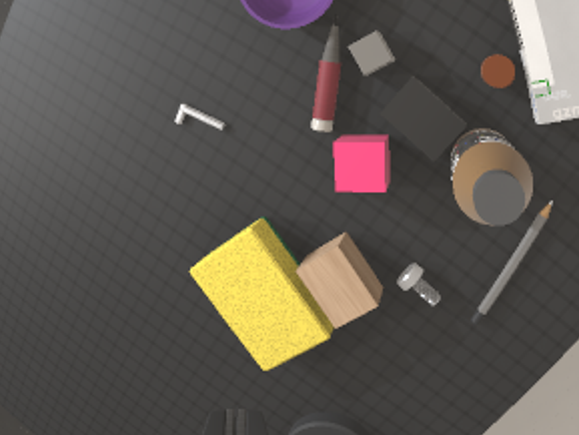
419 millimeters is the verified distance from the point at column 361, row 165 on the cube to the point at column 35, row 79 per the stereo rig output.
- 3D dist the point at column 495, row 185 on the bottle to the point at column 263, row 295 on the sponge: 279 millimeters
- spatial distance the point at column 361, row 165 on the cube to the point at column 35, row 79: 419 millimeters
